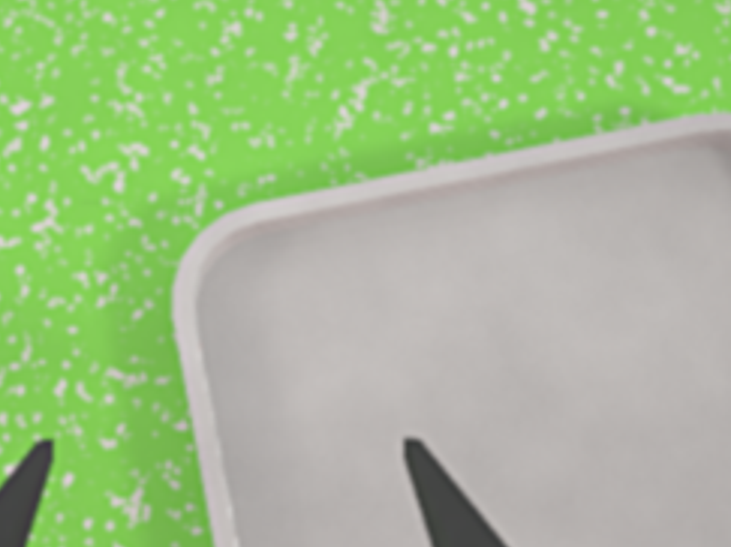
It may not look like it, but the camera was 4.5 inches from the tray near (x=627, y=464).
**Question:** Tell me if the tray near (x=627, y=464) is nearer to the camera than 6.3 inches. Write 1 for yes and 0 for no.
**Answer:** 1

